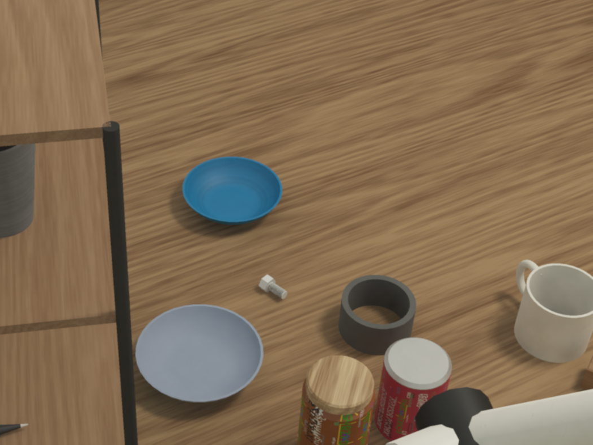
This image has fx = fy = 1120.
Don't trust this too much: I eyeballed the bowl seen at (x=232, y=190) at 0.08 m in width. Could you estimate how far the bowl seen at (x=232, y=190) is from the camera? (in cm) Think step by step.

Actual size ≈ 13.8 cm
Edges: (182, 190), (282, 190)
Apparent size = 282 − 182 = 100 px
Distance = focal length × actual size ÷ apparent size = 1120 × 13.8 ÷ 100 = 154.6 cm
